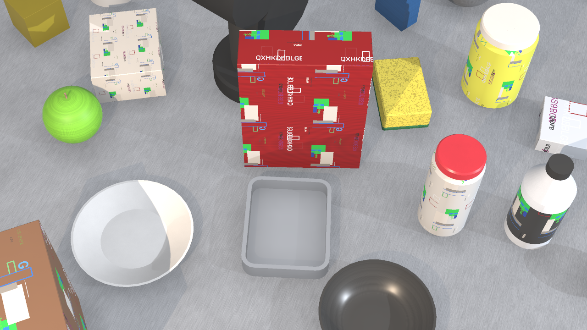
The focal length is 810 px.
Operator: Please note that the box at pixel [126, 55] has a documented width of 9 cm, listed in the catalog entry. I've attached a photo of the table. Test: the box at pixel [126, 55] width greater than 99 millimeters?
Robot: no
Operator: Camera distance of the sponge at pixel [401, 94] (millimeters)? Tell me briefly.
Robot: That's 1021 millimeters.
